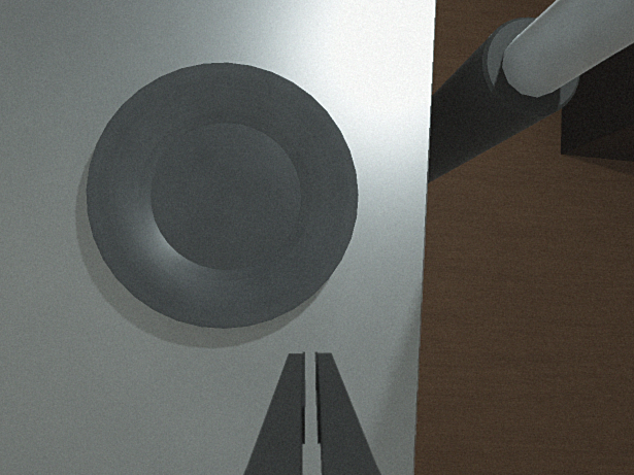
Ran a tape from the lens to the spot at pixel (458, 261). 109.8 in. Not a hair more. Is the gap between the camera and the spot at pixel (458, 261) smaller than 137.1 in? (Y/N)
Y

